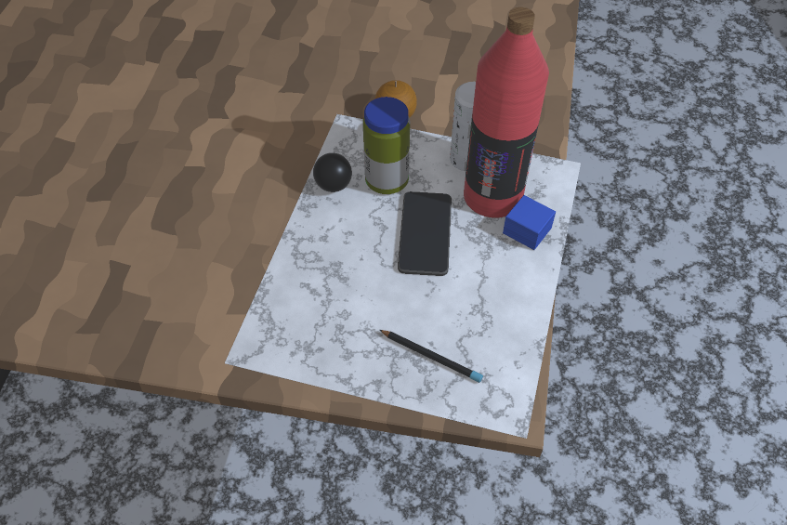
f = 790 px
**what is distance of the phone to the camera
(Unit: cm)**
111.4

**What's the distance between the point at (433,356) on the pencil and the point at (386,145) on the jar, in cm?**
29.6

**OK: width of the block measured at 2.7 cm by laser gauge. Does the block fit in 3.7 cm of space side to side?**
Yes.

